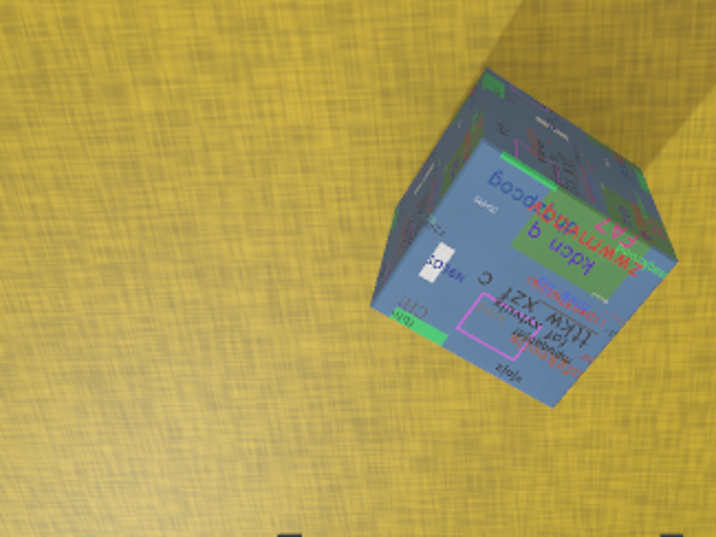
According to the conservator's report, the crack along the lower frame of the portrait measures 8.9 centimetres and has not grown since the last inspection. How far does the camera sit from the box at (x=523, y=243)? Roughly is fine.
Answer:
25 centimetres.
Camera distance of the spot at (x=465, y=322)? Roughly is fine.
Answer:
27 centimetres.
